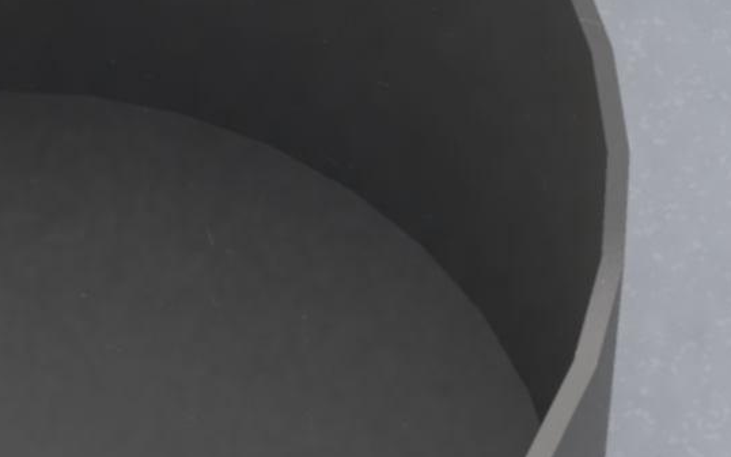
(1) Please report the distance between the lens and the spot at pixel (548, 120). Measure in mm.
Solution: Around 617 millimeters.
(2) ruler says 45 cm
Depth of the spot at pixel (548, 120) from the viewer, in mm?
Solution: Depth: 450 millimeters.
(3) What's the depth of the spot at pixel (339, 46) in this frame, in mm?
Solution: The depth is 490 millimeters.
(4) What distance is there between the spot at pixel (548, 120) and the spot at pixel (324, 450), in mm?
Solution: I get 61 millimeters.
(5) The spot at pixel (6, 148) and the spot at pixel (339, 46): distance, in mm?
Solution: 50 millimeters
